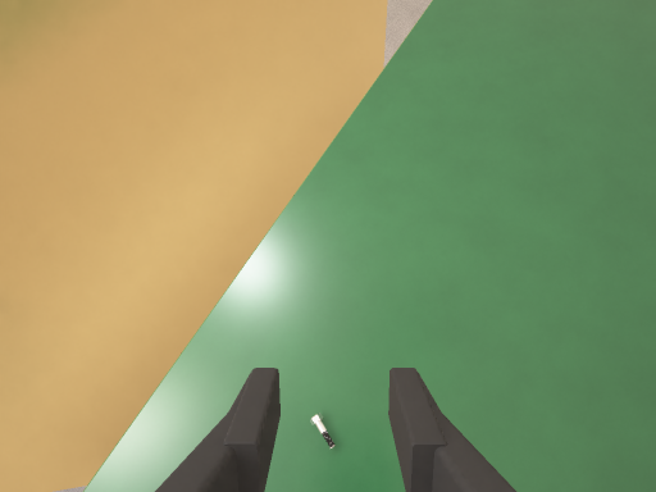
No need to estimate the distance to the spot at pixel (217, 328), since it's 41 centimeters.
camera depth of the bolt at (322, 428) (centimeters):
34.7
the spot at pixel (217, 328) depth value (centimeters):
41
